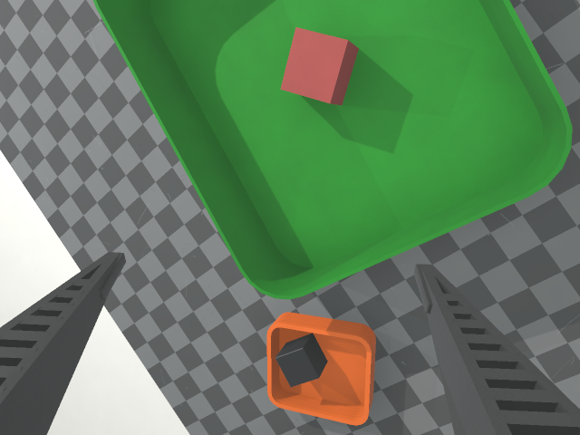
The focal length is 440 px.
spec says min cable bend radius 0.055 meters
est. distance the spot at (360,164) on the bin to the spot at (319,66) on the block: 0.084 meters
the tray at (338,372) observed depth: 0.391 meters
